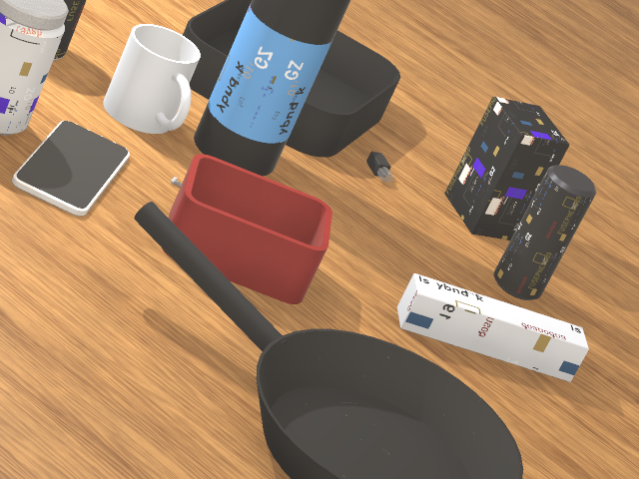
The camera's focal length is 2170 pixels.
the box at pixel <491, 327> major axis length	0.6 ft
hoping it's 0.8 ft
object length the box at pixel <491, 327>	0.6 ft
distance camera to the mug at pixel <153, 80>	7 ft
